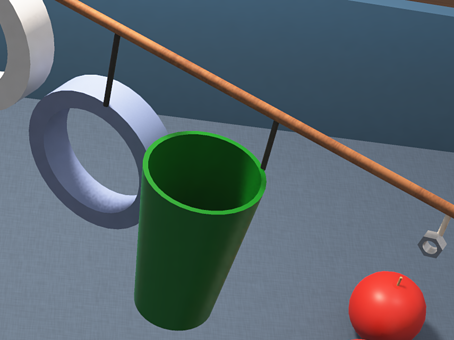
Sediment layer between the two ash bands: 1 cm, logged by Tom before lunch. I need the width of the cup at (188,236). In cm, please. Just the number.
6
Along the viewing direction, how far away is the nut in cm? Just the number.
64
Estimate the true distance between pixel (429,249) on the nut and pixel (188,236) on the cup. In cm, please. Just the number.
13
